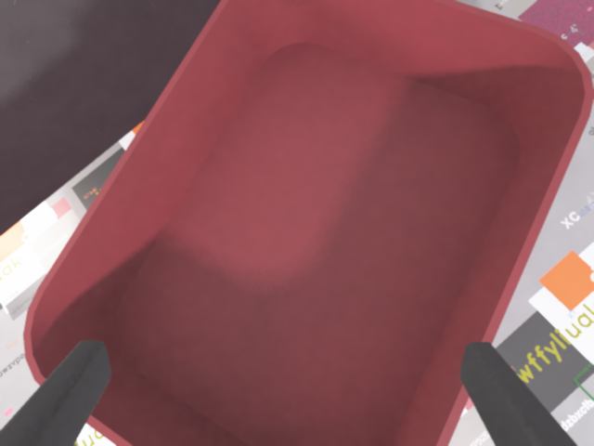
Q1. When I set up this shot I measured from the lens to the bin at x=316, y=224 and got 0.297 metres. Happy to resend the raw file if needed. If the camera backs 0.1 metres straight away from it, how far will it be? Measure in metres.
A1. 0.397 metres.

